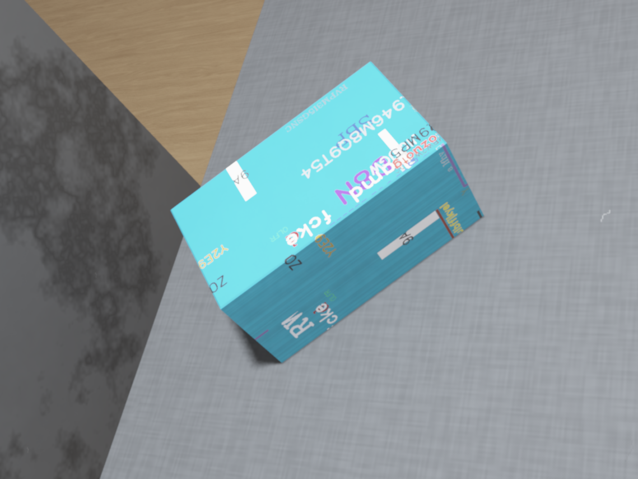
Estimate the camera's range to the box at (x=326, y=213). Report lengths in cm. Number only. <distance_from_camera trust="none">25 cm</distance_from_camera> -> 40.8
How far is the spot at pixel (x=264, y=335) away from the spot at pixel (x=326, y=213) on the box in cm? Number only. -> 7.4
